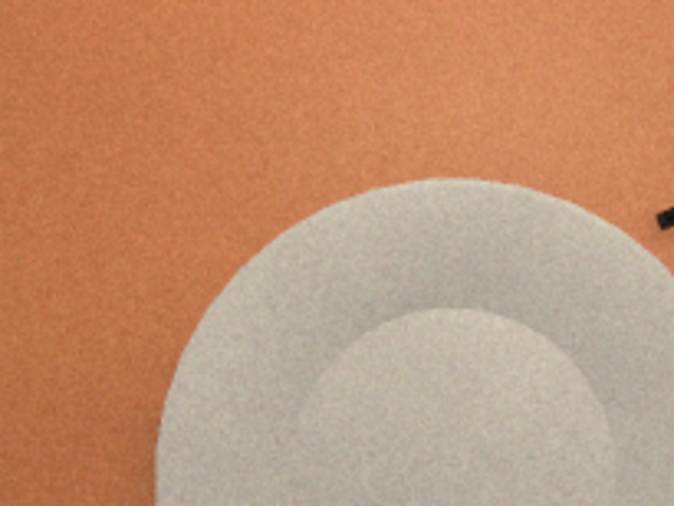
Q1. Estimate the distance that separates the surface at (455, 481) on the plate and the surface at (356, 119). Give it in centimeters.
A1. 11.8 centimeters.

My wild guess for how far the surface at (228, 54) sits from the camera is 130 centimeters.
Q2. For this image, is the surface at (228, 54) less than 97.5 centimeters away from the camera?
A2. Yes.

